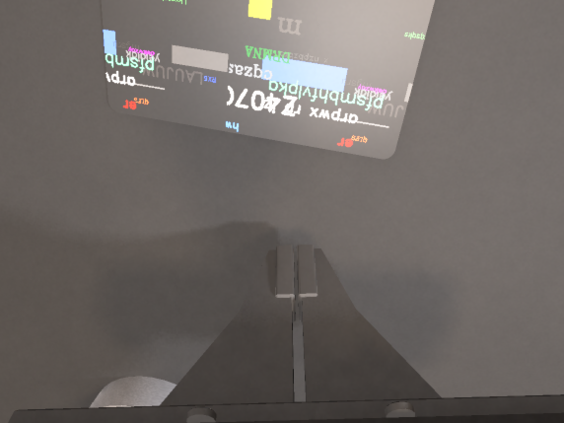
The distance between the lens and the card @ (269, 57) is 0.108m.
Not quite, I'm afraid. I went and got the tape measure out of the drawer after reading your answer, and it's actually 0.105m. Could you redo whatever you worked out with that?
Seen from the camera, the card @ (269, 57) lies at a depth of 0.105m.
